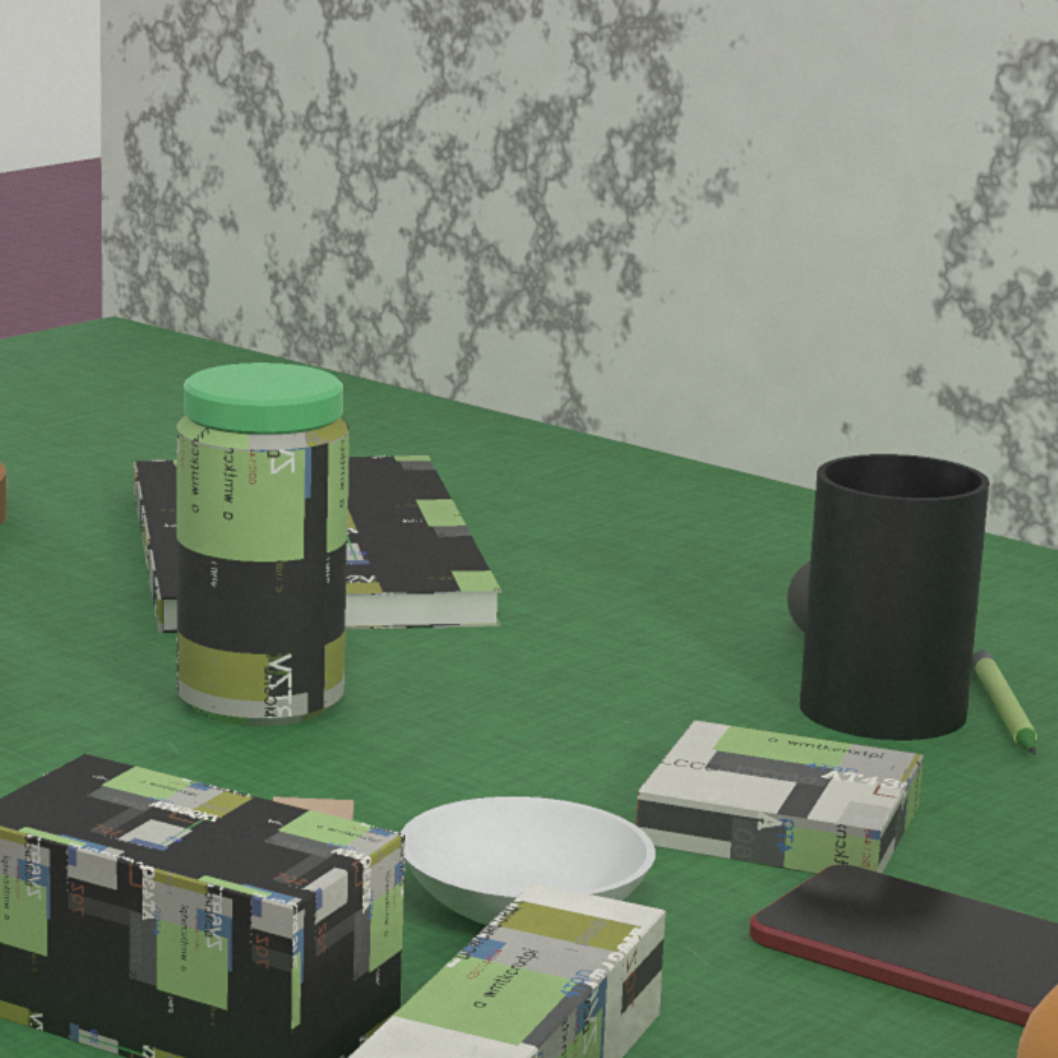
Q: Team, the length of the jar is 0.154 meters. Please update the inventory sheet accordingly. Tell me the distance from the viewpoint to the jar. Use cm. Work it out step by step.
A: True size ≈ 15.4 cm, as given
Edge pixels: (262, 363), (262, 724)
Apparent size = 724 − 363 = 361 px
Focal length ≈ 2880 px
Distance = focal length × true size / apparent size = 2880 × 15.4 / 361 = 122.9 cm
